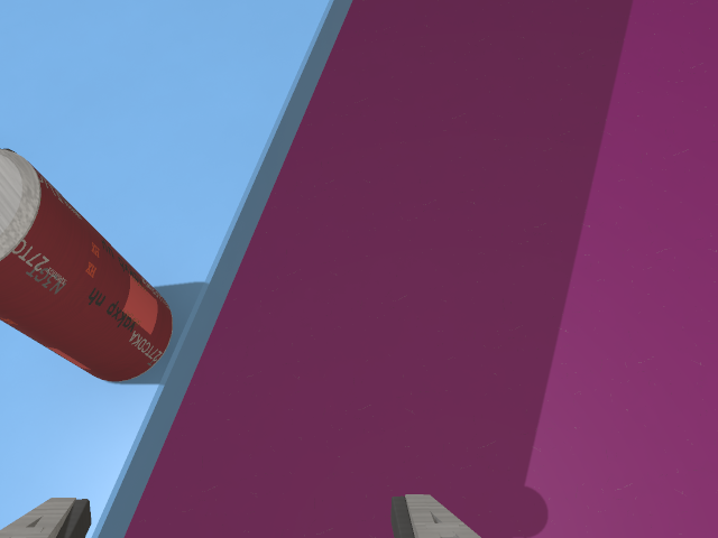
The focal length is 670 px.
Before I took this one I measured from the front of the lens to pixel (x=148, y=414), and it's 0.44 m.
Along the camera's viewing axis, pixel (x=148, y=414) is 0.44 m out.
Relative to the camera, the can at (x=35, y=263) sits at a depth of 0.31 m.
